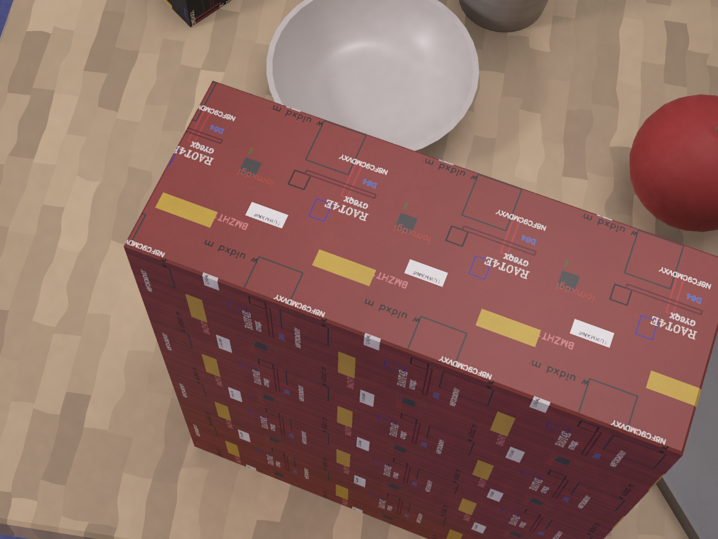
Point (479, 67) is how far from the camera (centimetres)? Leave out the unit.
63.6
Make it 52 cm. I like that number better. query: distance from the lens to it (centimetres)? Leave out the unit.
63.6
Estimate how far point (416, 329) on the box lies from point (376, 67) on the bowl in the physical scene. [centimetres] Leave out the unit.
31.1
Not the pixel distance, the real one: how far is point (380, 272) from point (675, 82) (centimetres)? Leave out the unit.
34.1
